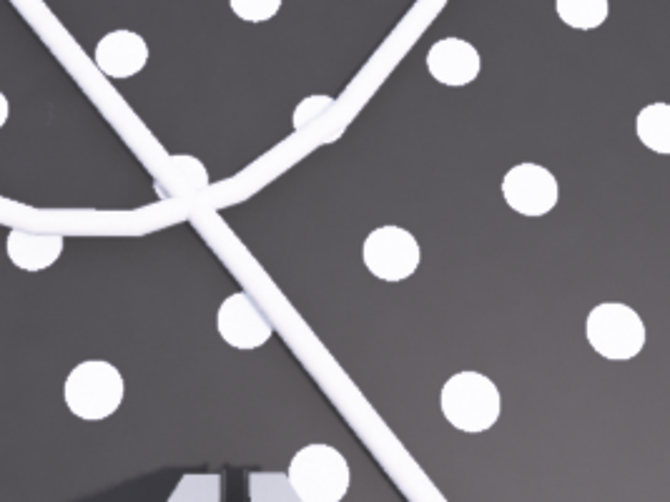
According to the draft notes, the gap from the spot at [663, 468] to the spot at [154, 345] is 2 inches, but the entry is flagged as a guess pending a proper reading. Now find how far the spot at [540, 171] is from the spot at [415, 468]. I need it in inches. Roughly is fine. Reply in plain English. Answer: The direct distance between the spot at [415, 468] and the spot at [540, 171] works out to 2 inches.
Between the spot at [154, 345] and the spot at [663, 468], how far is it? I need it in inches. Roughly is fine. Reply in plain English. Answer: The distance from the spot at [663, 468] to the spot at [154, 345] is 3 inches.
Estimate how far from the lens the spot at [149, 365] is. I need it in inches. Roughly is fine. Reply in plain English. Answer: Measured from the camera, the spot at [149, 365] is 5 inches away.
